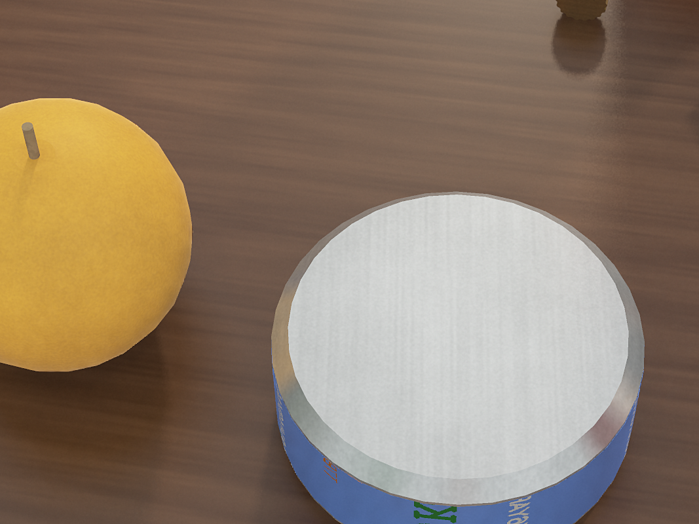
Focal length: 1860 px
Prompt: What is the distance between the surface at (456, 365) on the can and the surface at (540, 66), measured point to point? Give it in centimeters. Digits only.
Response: 12.8

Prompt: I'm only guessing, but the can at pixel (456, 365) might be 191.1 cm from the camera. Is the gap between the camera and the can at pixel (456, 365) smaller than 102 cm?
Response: yes

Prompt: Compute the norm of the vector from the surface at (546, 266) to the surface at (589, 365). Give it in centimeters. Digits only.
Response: 2.8

